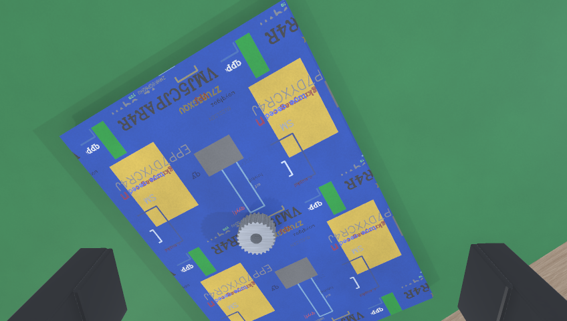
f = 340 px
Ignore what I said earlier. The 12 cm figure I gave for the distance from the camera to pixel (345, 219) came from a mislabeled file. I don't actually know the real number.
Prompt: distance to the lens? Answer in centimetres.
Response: 21

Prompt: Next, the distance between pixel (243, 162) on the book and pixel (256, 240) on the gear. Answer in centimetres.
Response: 5

